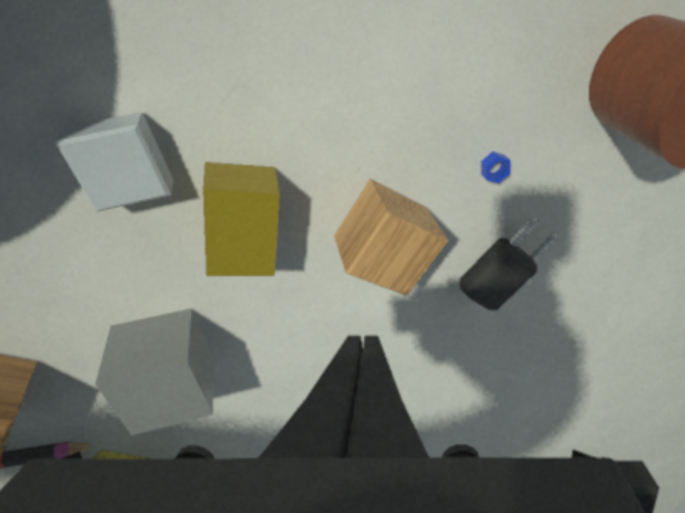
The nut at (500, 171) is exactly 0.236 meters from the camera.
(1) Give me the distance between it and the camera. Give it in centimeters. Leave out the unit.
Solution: 23.6
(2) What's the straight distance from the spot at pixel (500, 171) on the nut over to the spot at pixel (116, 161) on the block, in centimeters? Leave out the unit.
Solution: 16.5
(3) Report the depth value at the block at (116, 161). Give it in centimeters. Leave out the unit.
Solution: 19.1
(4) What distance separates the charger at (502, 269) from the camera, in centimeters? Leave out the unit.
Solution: 25.2
